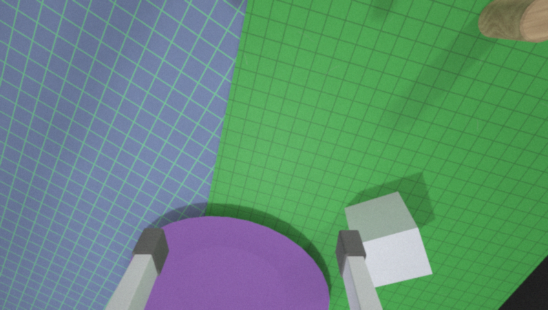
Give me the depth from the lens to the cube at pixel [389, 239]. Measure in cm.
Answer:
27.5
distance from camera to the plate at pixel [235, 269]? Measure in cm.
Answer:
38.5
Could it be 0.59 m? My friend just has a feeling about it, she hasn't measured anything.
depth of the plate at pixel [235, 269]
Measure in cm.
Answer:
38.5
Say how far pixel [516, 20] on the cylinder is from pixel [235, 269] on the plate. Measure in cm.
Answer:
37.3
